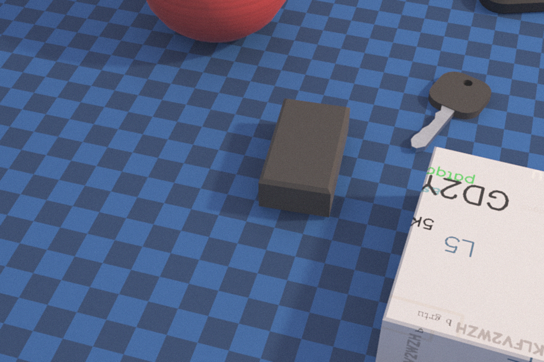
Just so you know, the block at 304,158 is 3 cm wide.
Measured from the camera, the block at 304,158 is 35 cm away.
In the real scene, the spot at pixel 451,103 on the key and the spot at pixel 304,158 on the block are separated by 8 cm, point to point.
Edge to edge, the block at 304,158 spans 3 cm.
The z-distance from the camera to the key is 39 cm.
